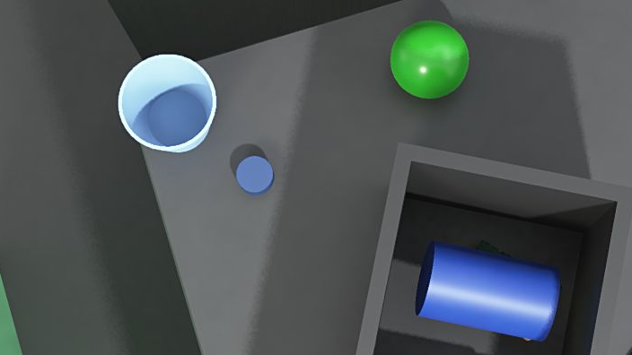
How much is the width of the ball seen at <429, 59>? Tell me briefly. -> 0.07 m, roughly.
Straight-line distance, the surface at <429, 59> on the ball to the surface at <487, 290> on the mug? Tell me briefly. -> About 0.23 m, straight-line.
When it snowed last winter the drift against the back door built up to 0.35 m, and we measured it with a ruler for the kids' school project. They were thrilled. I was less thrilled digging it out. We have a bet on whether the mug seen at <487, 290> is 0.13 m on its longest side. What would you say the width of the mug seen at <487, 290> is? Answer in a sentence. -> I'd put it at 0.07 m.
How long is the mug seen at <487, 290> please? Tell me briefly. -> around 0.12 m
